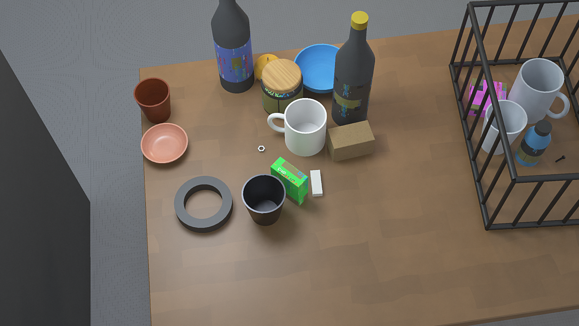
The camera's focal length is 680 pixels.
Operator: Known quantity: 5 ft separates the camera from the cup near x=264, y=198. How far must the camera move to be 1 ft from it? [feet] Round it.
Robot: 4 ft
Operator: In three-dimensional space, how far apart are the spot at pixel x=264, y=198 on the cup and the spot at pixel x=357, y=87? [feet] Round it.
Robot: 1 ft
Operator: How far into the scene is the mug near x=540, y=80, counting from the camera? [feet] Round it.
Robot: 5 ft
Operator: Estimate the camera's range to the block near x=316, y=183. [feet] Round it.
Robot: 5 ft
